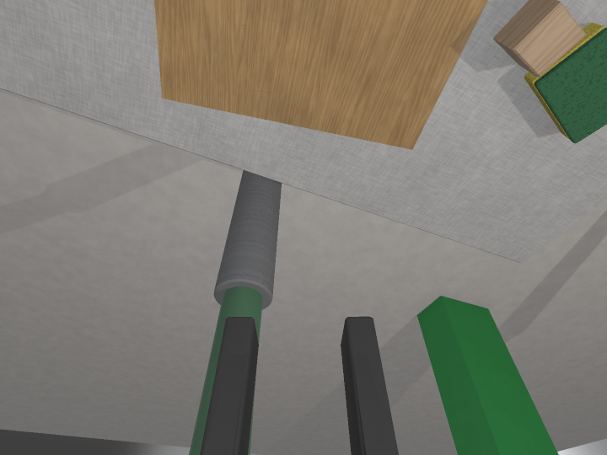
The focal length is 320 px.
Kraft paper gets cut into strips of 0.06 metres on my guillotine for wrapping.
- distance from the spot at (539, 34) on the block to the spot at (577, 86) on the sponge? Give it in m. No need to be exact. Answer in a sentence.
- My estimate is 0.07 metres.
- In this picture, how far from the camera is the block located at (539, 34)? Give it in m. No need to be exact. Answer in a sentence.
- It's about 0.24 metres away.
